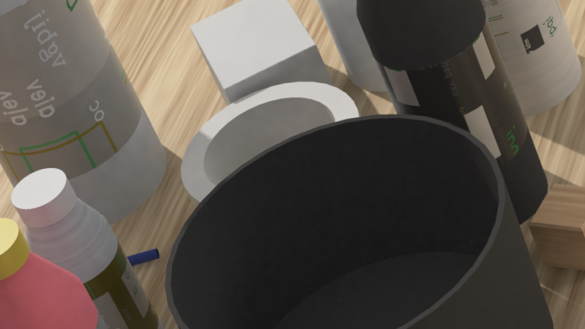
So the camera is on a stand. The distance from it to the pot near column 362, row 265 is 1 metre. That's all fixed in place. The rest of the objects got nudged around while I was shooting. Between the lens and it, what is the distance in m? 1 metre
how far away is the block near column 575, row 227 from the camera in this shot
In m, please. 0.939 metres
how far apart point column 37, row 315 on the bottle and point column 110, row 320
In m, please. 0.092 metres
